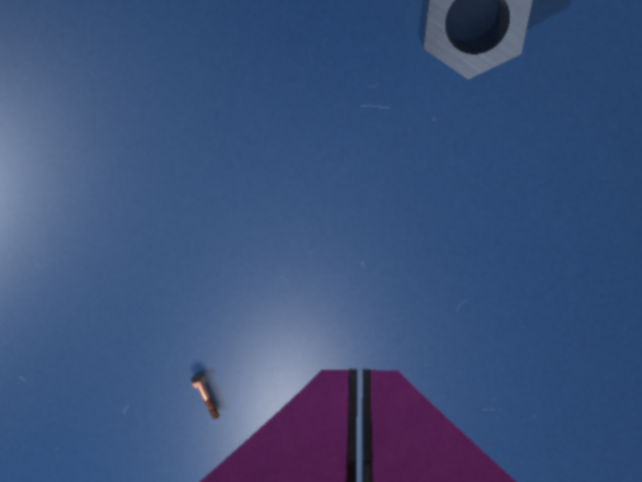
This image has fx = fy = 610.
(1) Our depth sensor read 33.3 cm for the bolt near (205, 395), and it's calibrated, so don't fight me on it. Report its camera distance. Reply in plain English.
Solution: The stated value is 33.3 cm.
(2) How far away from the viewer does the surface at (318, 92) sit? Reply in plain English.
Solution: That's 24.5 cm.
